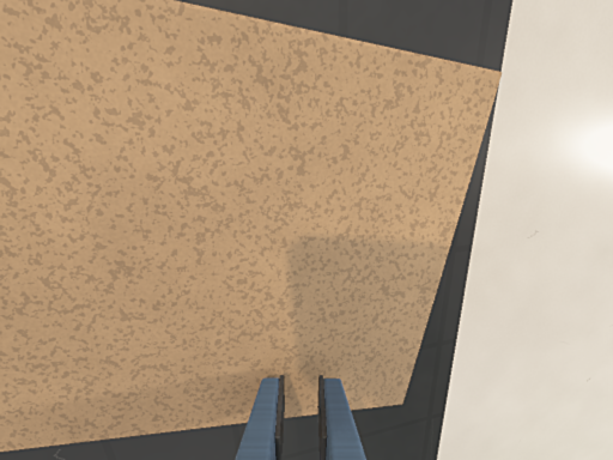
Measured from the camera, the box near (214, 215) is 7.4 cm away.
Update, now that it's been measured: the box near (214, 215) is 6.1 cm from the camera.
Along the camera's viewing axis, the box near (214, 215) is 6.1 cm out.
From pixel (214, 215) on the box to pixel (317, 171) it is 2.1 cm.
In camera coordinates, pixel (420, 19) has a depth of 7.9 cm.
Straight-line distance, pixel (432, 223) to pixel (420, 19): 5 cm.
